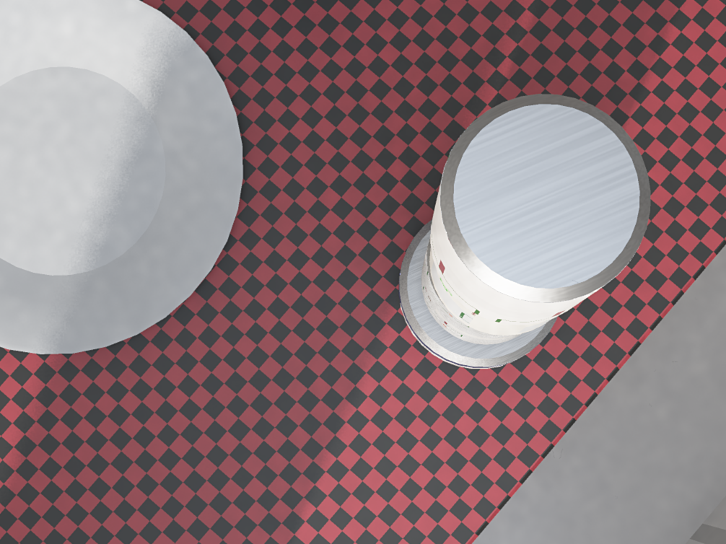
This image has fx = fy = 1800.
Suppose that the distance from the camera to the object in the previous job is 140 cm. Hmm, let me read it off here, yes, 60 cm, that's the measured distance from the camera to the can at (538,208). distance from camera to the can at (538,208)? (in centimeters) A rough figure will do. 60 cm.
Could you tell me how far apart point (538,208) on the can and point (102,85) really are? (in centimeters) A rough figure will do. 49 cm.
